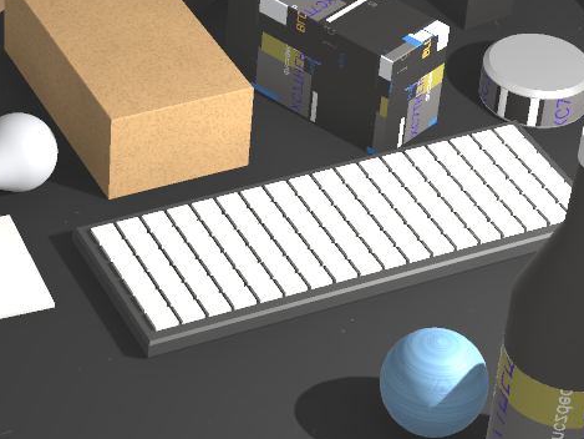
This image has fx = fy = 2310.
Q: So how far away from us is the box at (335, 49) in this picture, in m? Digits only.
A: 1.68
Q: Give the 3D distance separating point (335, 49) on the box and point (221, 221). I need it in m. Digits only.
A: 0.17
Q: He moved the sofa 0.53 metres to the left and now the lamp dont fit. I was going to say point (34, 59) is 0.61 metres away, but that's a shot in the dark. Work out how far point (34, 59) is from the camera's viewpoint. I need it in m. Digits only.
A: 1.72
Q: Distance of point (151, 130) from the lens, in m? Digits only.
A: 1.62
